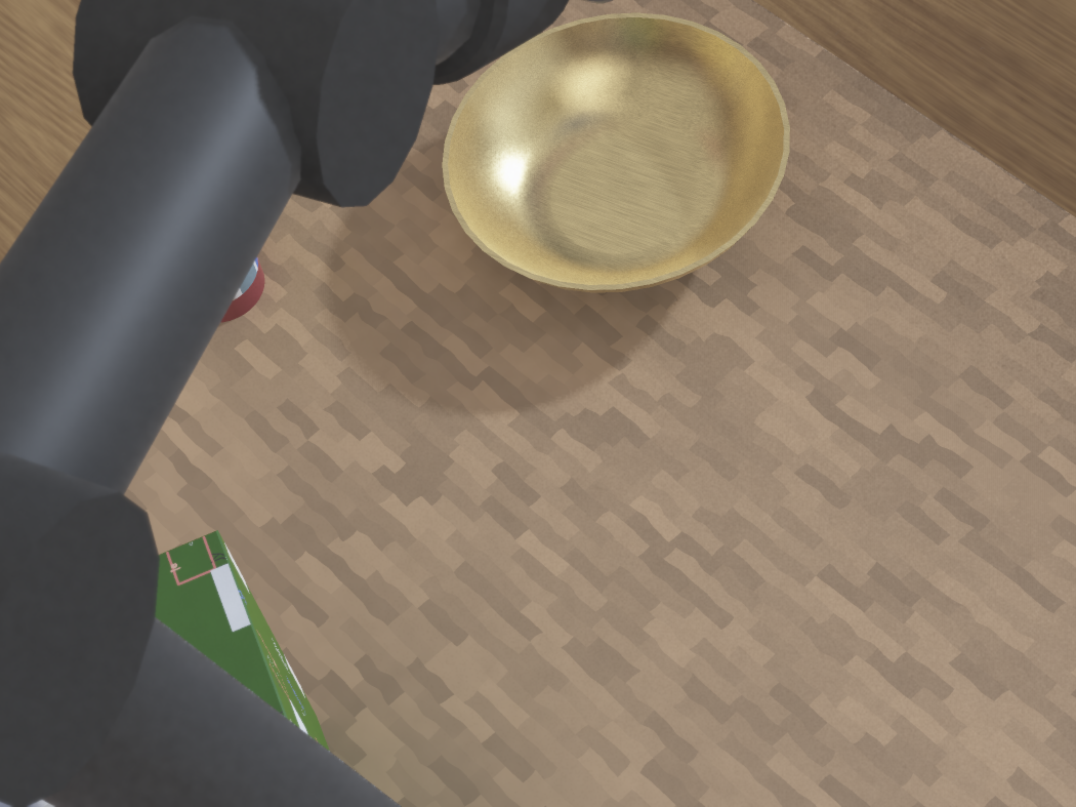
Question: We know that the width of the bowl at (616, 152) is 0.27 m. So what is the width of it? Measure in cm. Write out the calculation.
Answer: Actual size ~ 27.0 cm, as given
So the width is 27.0 cm.
